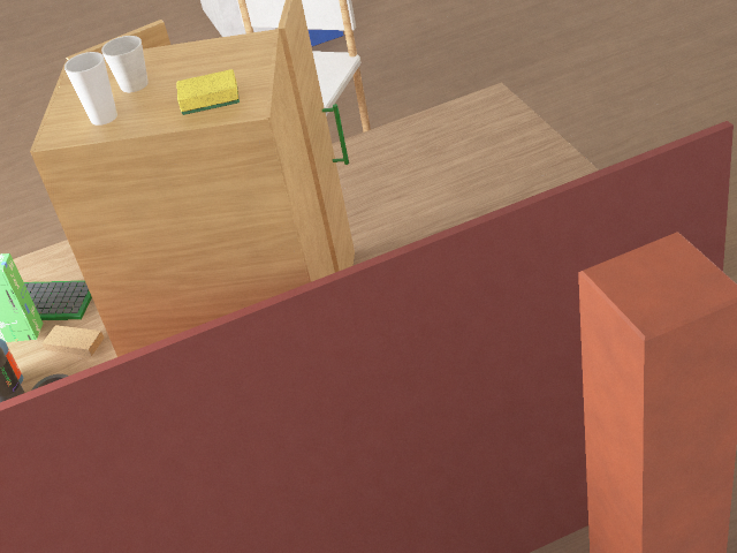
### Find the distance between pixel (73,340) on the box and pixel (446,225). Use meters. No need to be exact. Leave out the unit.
0.9

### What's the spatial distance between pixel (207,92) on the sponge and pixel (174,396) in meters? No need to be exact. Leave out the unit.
0.5

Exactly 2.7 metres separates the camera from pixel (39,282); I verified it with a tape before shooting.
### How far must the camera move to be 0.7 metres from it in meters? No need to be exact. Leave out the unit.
2

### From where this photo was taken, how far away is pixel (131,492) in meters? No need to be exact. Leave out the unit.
2.1

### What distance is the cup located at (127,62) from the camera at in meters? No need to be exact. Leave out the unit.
1.9

